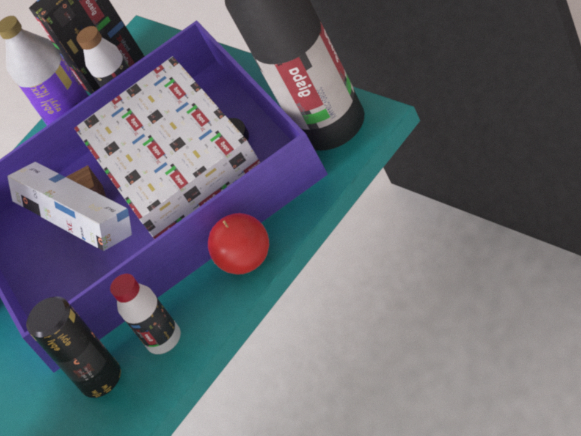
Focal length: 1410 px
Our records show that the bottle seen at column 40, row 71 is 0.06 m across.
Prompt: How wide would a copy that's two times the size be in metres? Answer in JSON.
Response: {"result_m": 0.12}

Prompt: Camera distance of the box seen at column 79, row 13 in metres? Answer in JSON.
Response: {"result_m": 1.67}

